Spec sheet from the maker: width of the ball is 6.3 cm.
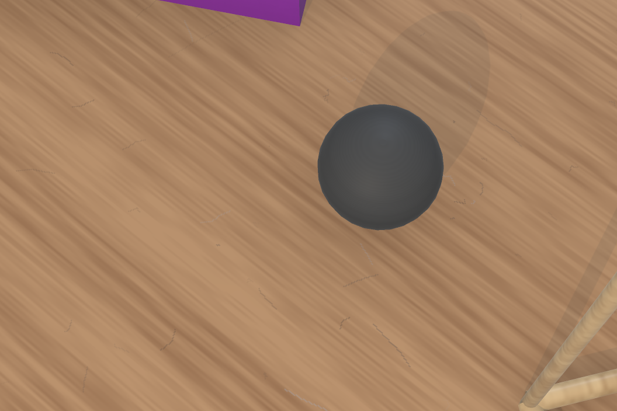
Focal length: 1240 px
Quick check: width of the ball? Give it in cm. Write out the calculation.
True size ~ 6.3 cm (as stated)
No estimate is needed, so the answer is 6.3 cm.
